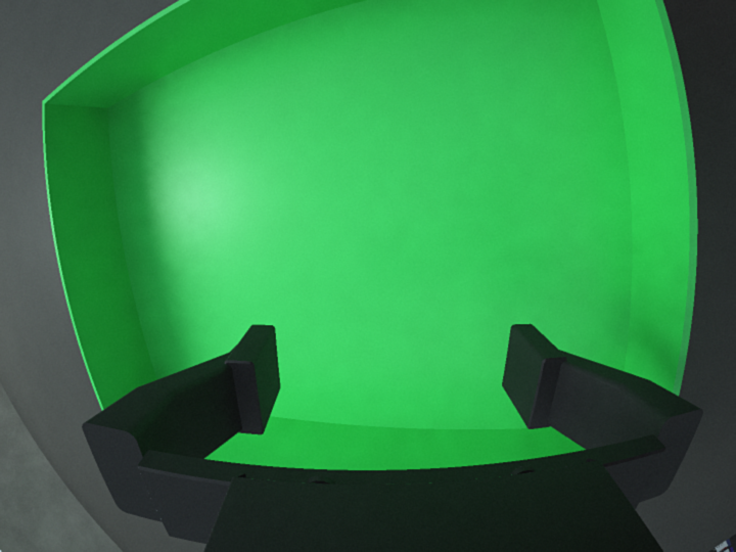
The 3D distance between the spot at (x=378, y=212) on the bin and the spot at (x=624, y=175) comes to 11.7 centimeters.
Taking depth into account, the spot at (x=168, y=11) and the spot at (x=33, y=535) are 73.4 centimeters apart.
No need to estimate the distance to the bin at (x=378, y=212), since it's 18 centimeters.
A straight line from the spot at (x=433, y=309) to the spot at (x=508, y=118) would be 9.6 centimeters long.
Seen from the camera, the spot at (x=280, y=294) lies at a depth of 20.7 centimeters.
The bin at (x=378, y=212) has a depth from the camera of 18 centimeters.
